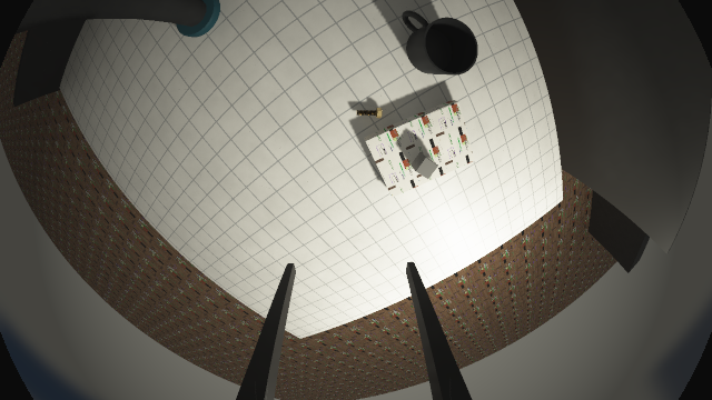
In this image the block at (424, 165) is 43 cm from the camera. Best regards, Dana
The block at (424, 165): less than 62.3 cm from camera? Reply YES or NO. YES
